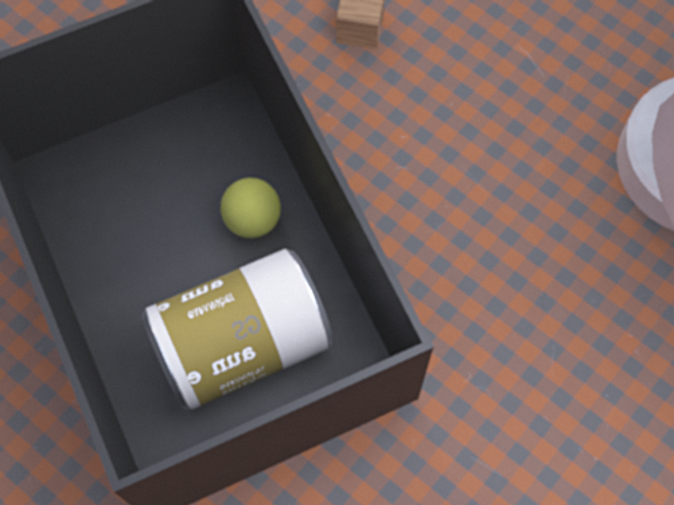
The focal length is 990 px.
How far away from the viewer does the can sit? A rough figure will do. ~63 cm
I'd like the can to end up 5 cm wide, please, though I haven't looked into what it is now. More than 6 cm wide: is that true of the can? yes
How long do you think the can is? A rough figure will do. ~11 cm
